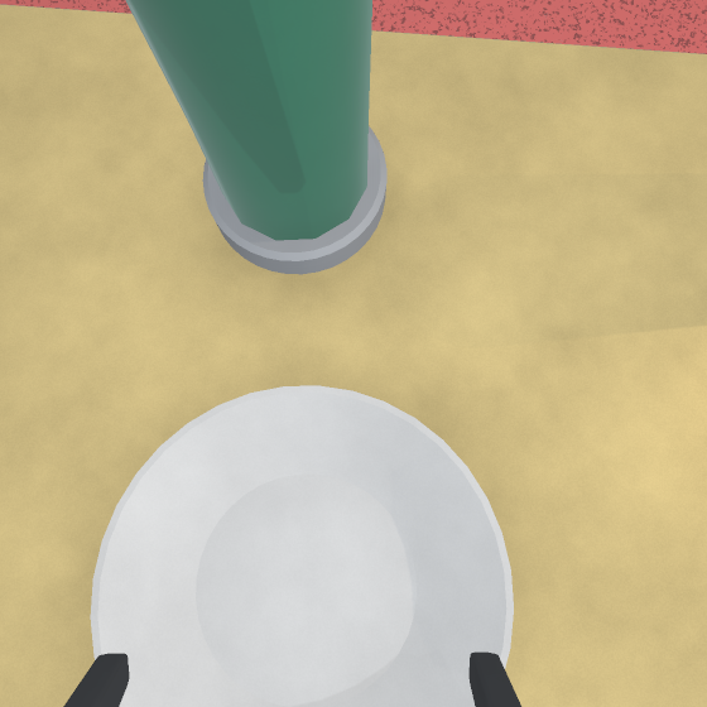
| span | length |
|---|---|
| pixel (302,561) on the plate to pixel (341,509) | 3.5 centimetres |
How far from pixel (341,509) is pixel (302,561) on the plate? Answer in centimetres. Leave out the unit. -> 3.5
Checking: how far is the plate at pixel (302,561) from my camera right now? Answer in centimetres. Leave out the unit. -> 34.3
